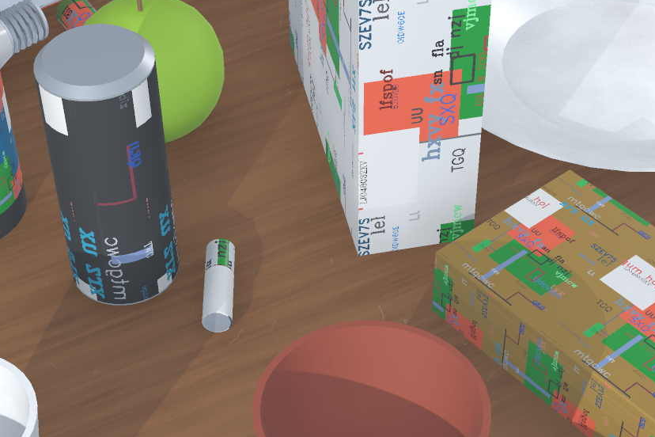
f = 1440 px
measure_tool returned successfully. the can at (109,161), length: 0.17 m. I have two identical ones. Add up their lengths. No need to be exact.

It works out to 0.34 m.

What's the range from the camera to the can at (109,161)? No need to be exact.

0.78 m from the camera.

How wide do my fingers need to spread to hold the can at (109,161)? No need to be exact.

0.06 m wide.

